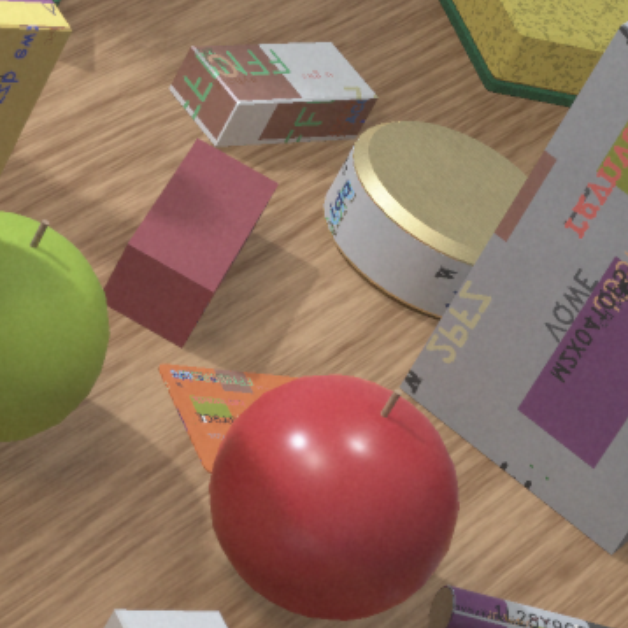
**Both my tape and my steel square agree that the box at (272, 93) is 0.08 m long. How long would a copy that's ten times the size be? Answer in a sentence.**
Going by the figure you gave, it's 0.8 m.

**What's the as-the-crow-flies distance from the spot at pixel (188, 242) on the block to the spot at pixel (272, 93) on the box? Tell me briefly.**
Straight line: 0.13 m.

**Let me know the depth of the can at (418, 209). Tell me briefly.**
1.31 m from the camera.

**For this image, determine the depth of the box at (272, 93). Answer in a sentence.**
That's 1.36 m.

